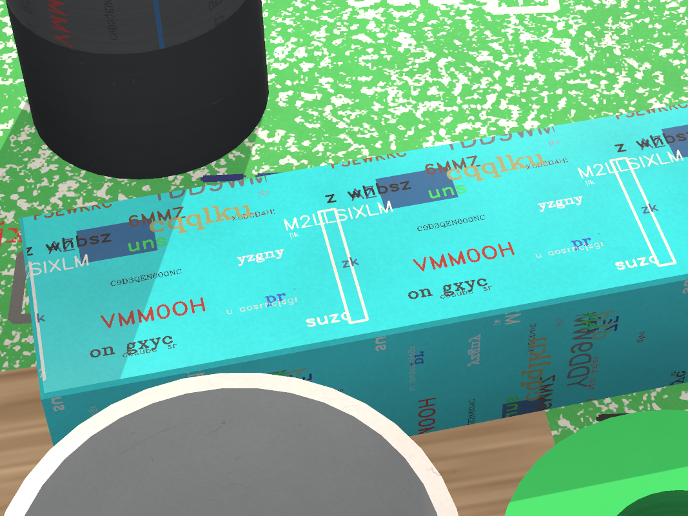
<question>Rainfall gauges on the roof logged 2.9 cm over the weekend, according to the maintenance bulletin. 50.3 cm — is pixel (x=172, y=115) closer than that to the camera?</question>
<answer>Yes.</answer>
